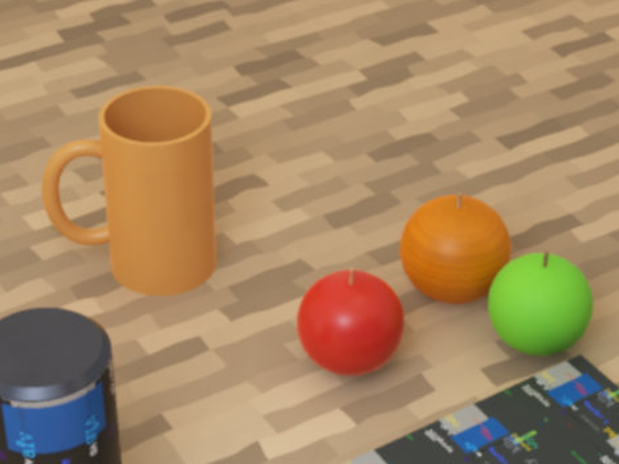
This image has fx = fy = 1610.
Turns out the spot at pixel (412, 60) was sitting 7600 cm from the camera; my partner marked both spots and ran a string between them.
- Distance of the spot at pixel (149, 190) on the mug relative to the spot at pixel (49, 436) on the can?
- Around 22 cm
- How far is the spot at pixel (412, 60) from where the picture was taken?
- I think there's been a mix-up: it looks like 122 cm, not 7600 cm.
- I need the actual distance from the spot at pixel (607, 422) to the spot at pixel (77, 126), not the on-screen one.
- Around 45 cm
